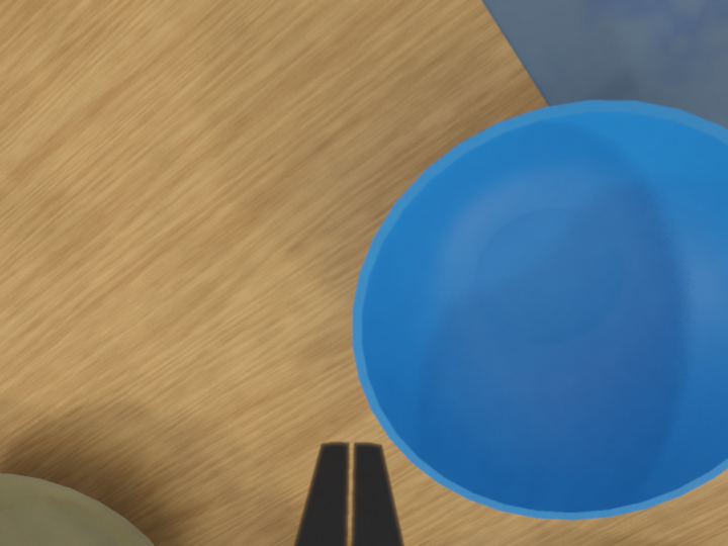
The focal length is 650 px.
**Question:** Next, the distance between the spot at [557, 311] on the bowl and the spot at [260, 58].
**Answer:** 5.5 inches.

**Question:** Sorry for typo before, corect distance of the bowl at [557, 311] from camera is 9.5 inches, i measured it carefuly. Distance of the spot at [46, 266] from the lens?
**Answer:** 10 inches.

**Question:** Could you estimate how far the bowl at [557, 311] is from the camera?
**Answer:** 9.5 inches.

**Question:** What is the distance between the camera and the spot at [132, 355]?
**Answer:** 10.4 inches.

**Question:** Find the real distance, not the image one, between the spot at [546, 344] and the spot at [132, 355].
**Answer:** 6.5 inches.

